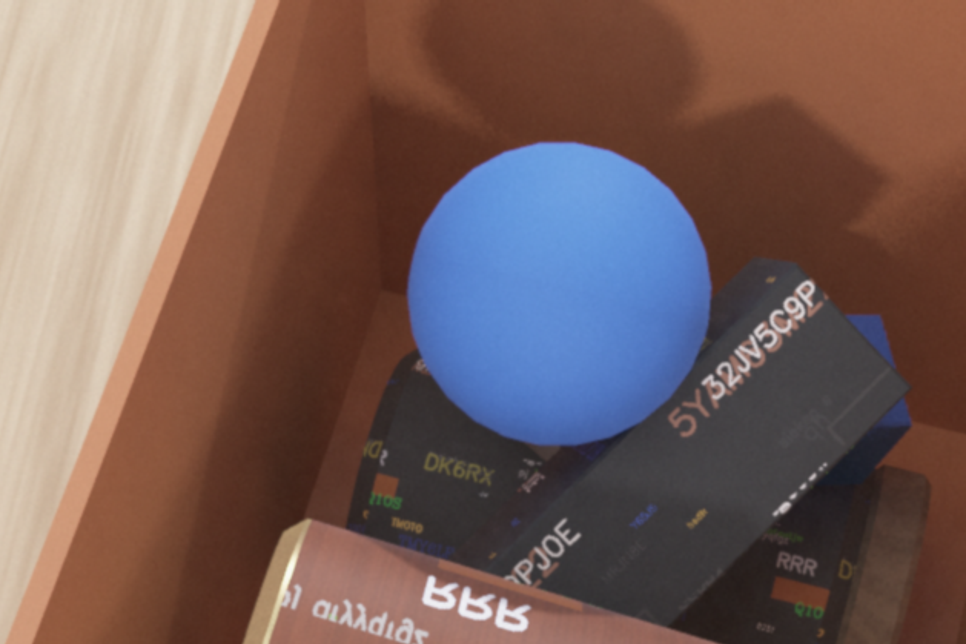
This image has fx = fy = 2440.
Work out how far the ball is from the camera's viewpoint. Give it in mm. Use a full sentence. In camera coordinates, the ball has a depth of 508mm.
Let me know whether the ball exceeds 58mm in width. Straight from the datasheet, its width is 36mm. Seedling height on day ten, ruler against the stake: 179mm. no
